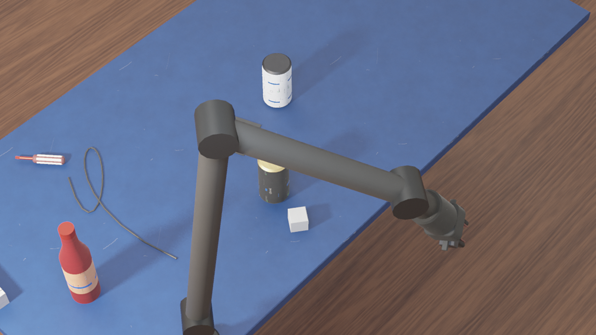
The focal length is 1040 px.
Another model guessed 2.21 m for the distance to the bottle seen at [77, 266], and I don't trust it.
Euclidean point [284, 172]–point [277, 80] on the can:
0.26 m
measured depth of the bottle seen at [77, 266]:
1.98 m
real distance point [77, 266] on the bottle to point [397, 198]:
0.7 m
